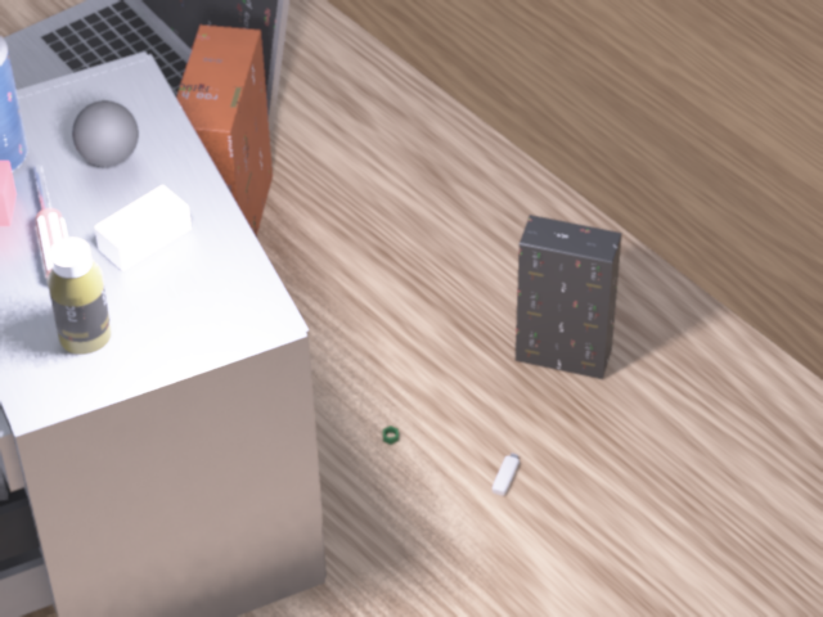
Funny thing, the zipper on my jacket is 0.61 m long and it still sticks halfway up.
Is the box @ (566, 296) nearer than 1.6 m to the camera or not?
no
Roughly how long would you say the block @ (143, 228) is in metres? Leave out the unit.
0.08
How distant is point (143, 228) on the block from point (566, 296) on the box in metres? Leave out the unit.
0.48
